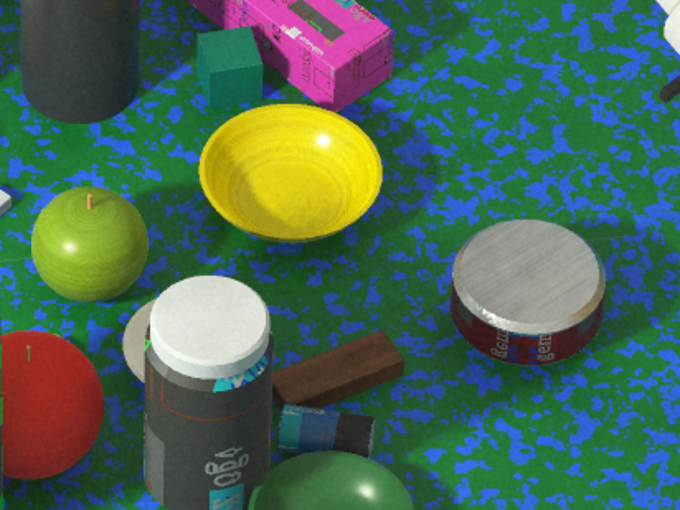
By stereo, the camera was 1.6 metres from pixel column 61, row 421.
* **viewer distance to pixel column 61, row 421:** 1.6 metres
